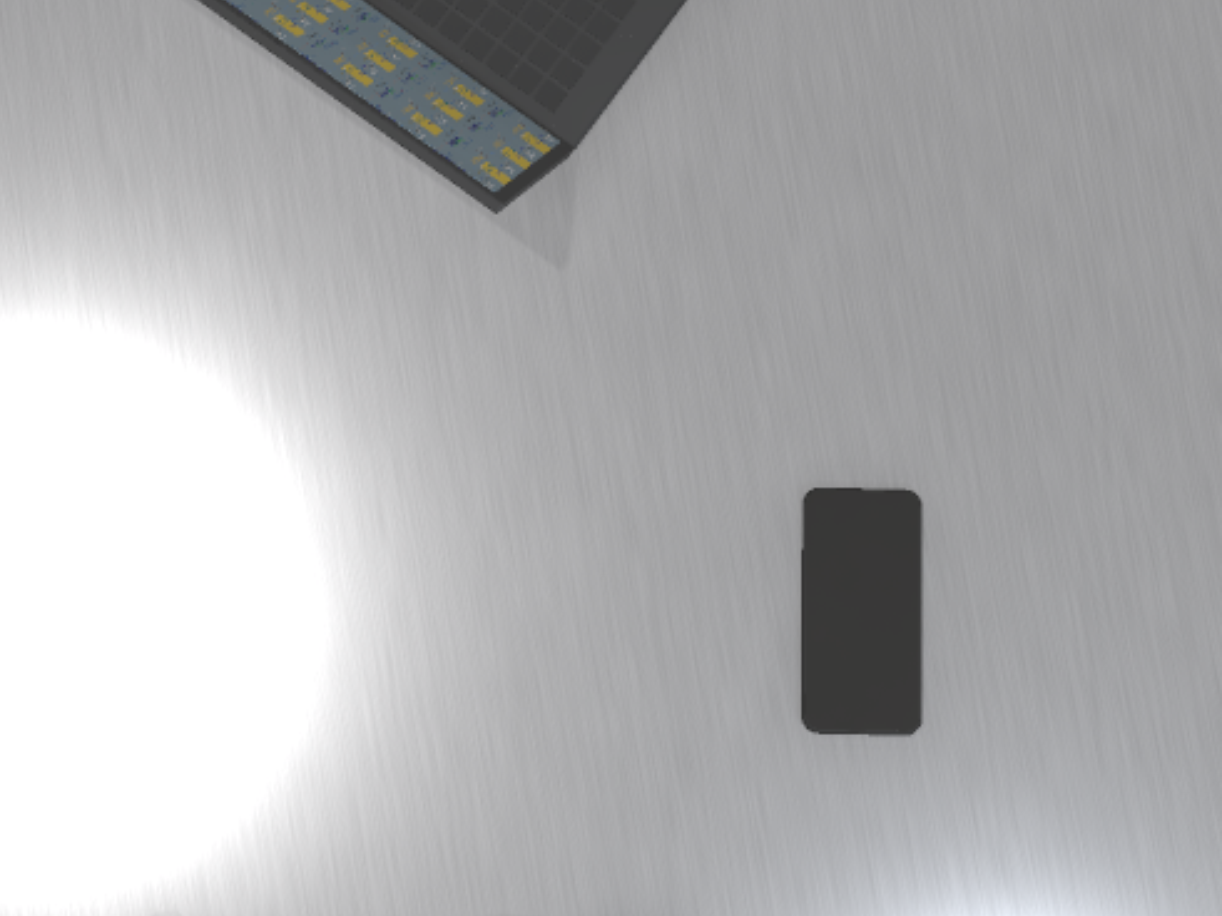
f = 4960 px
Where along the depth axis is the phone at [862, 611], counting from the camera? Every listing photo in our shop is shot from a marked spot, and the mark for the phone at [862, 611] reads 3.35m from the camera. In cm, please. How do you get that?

Depth ≈ 335.0 cm, as given
No estimate is needed, so the answer is 335.0 cm.
